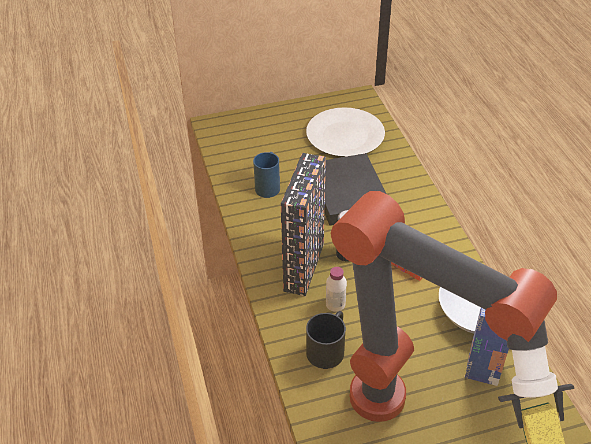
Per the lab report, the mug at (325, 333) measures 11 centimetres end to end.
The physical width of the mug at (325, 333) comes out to 8 centimetres.
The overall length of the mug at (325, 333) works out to 11 centimetres.
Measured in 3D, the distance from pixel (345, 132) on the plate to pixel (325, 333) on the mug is 69 centimetres.
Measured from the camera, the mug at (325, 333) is 161 centimetres away.
